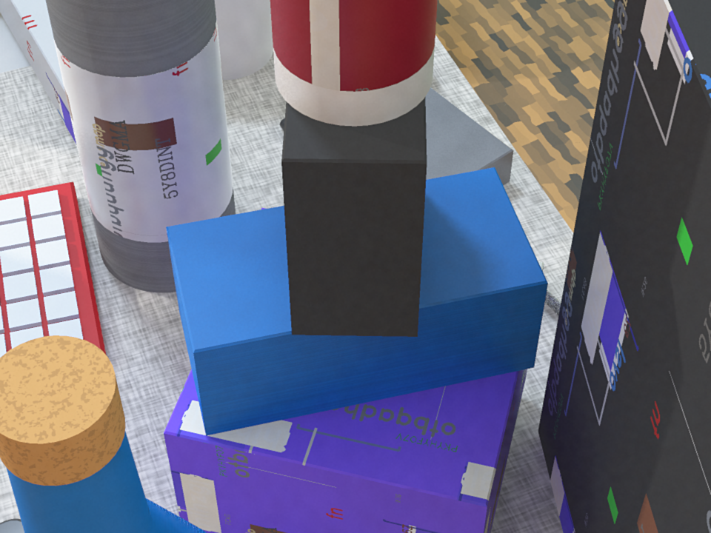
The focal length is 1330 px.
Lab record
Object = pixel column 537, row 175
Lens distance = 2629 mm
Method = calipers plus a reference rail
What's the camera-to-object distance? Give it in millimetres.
2629 mm
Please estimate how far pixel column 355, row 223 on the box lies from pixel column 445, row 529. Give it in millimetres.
189 mm
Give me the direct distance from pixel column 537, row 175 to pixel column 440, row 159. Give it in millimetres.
1724 mm
